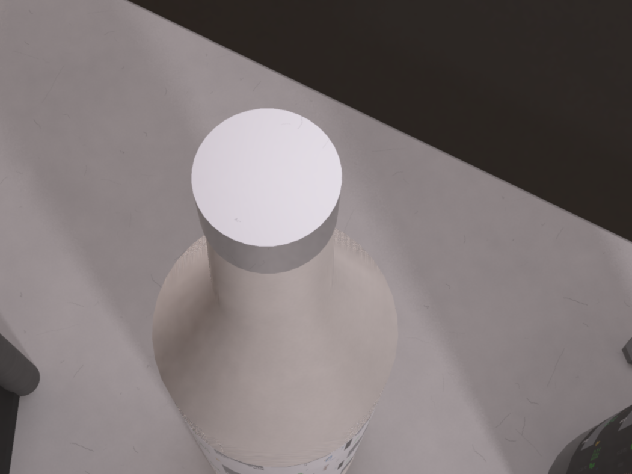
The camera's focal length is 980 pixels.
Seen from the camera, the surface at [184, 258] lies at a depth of 0.3 metres.
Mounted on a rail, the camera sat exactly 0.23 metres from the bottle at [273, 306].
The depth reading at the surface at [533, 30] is 0.83 metres.
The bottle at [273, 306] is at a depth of 0.23 metres.
